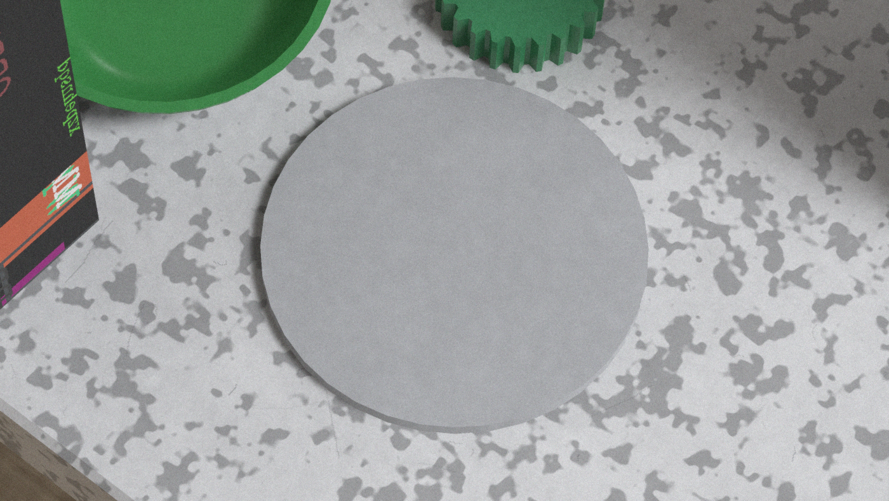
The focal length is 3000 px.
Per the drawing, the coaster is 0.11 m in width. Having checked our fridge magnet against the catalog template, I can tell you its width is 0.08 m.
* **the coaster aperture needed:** 0.11 m.
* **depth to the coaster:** 0.85 m.
